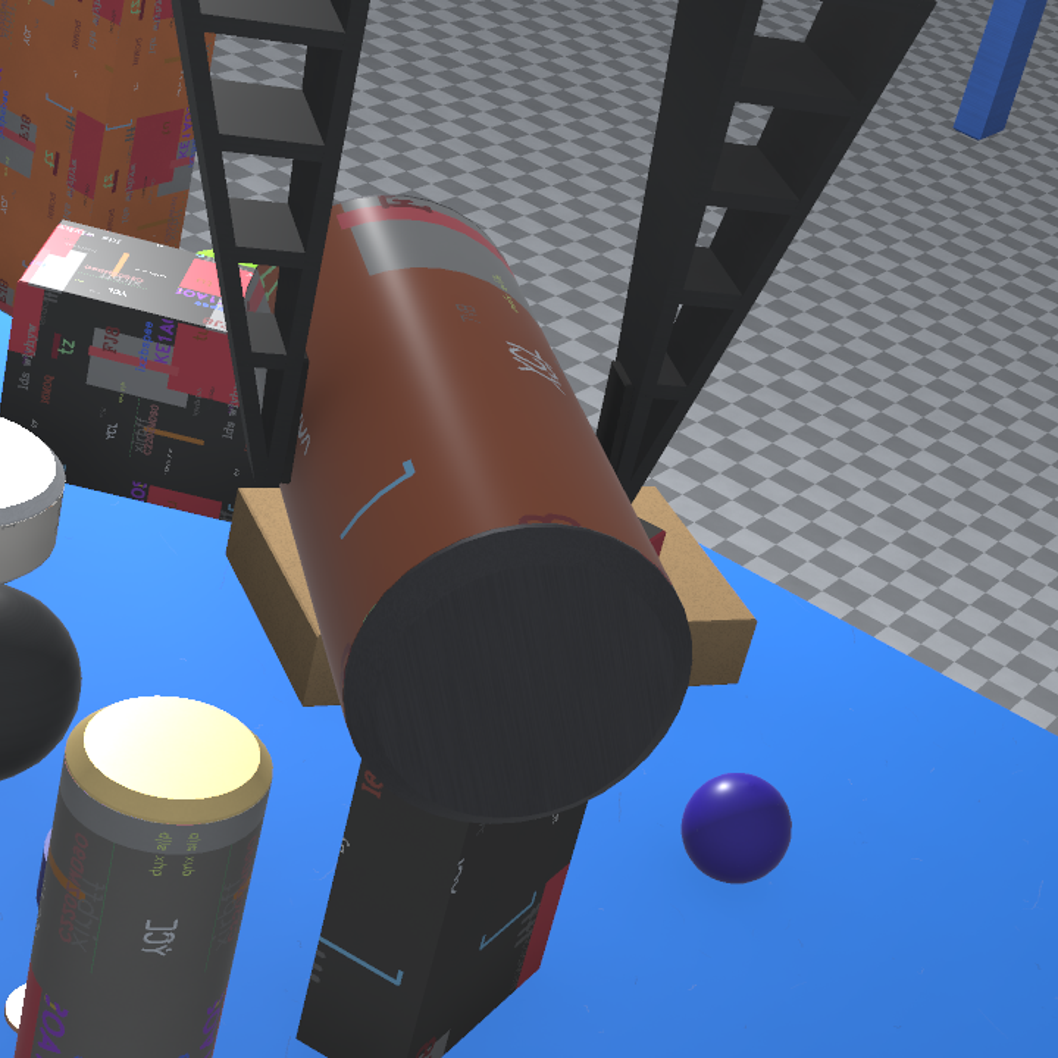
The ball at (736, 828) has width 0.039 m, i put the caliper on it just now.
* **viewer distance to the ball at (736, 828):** 0.873 m
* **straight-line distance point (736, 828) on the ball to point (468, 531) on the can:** 0.525 m
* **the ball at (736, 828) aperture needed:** 0.039 m
